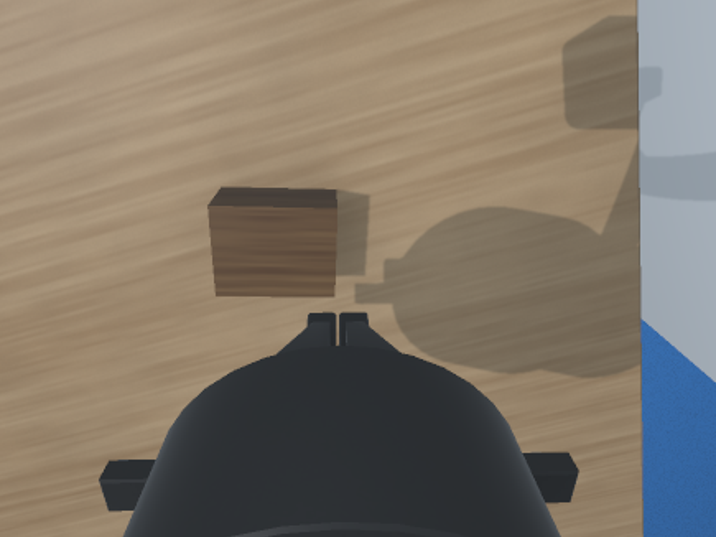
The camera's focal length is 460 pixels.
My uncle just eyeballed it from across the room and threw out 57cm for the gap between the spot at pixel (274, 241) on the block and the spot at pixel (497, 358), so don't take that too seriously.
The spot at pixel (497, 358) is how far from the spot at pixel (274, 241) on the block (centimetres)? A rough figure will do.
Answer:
13cm
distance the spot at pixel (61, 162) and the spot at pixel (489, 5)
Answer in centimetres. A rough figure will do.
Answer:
17cm
